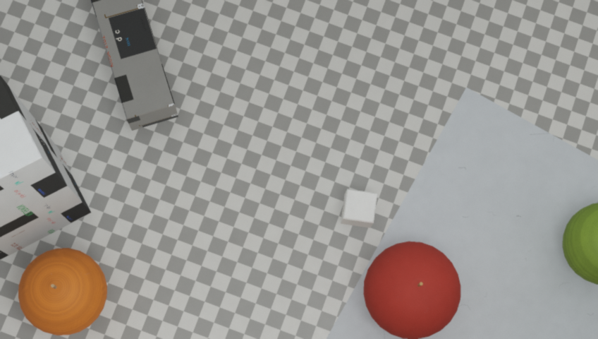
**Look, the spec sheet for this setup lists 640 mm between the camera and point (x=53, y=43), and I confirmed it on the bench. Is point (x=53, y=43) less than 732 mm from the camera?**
yes

